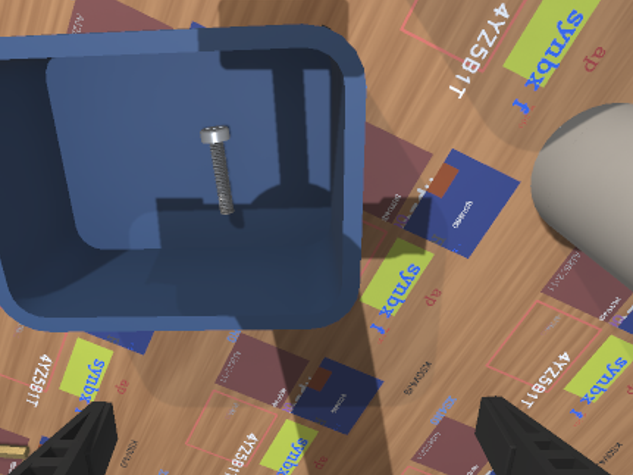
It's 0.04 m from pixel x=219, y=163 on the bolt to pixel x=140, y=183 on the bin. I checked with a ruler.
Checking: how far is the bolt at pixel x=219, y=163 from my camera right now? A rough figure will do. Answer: That's 0.21 m.
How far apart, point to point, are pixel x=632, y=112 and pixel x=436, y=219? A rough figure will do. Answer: I get 0.08 m.
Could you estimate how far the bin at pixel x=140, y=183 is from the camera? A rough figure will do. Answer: The depth is 0.22 m.
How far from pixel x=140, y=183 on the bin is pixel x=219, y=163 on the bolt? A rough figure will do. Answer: The answer is 0.04 m.
